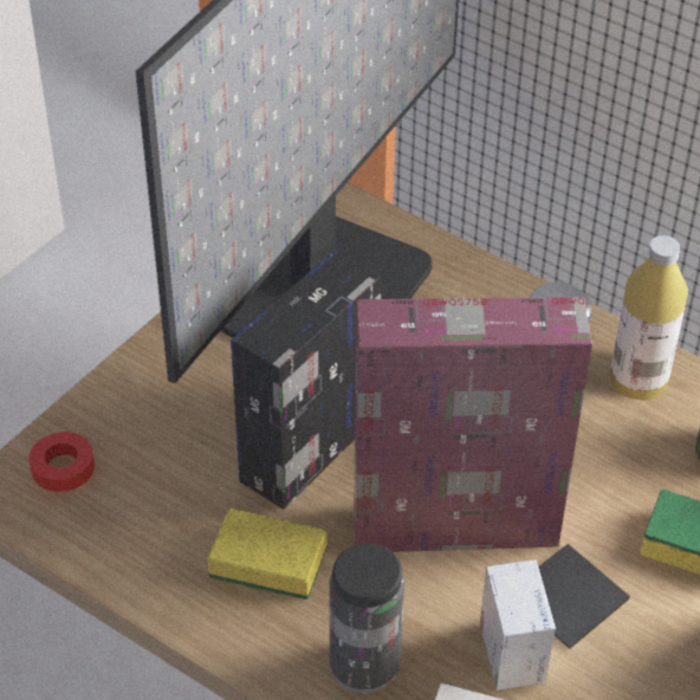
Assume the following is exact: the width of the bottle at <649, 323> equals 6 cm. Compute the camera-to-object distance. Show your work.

Actual size ≈ 6.0 cm (as stated)
Opposite edges: (621, 311), (680, 323)
Size in pixels = √((680 − 621)² + (323 − 311)²) = 60 px
Focal length ≈ 1660 px
Distance = focal length × actual size / size in pixels = 1660 × 6.0 / 60 = 166.0 cm
